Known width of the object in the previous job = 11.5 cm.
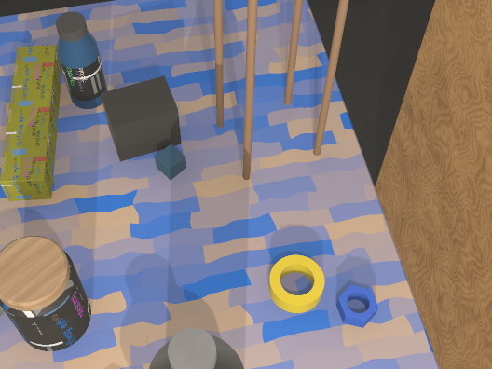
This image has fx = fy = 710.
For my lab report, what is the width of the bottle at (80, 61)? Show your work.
Depth ≈ 74.7 cm
Edges: (60, 65), (99, 55)
Span in pixels = sqrt((99 - 60)^2 + (65 - 55)^2) = 40 px
True span = depth * span in pixels / focal length = 74.7 * 40 / 710 = 4.2 cm
